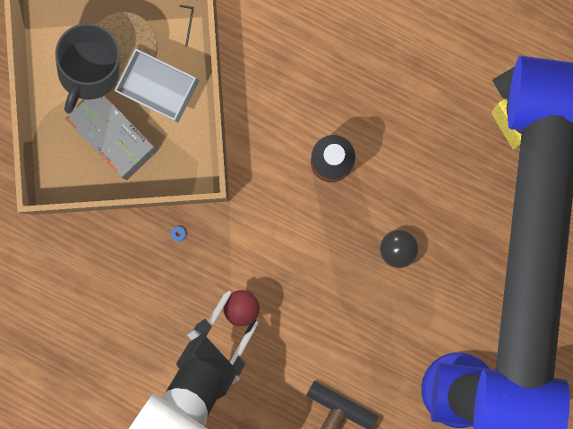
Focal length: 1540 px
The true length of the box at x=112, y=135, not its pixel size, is 13 centimeters.
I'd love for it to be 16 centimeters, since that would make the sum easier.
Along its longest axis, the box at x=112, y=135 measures 13 centimeters.
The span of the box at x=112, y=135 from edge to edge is 6 centimeters.
